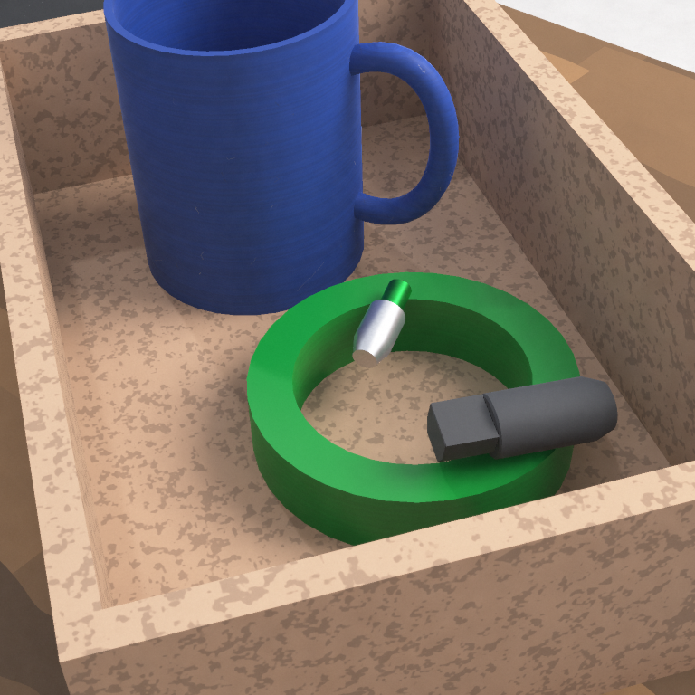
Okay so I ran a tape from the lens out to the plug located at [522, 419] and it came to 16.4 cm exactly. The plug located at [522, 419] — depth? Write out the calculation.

Depth = 16.4 cm (from the question)
Answer: 16.4 cm
